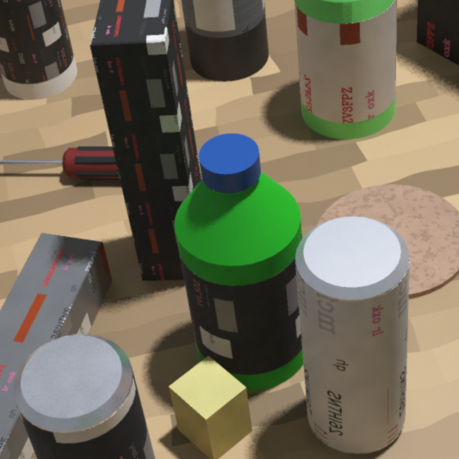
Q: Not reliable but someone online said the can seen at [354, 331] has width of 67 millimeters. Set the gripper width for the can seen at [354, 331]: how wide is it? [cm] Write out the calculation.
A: Depth ≈ 55.2 cm
Edge pixels: (301, 334), (406, 334)
Size in pixels = 406 - 301 = 105 px
Focal length ≈ 1140 px
Actual size = depth · size in pixels / focal length = 55.2 · 105 / 1140 = 5.1 cm
